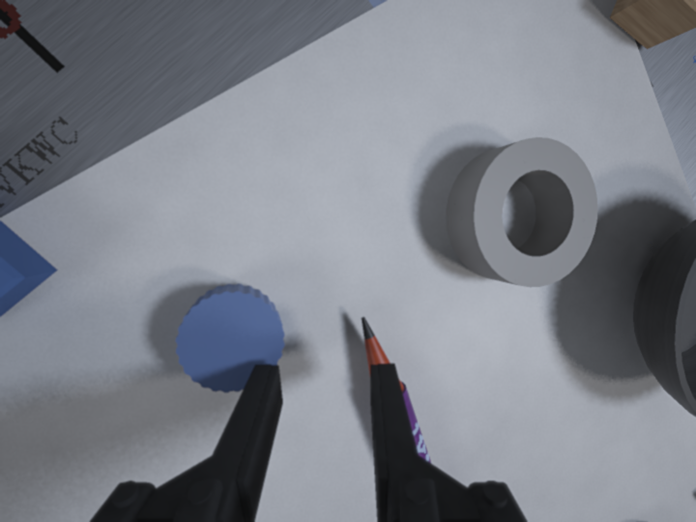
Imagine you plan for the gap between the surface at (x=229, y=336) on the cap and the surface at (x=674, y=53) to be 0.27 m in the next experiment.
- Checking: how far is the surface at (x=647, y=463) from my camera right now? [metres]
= 0.19
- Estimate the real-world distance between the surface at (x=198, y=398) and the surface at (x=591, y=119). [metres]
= 0.2
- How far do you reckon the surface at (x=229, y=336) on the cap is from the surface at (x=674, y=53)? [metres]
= 0.23
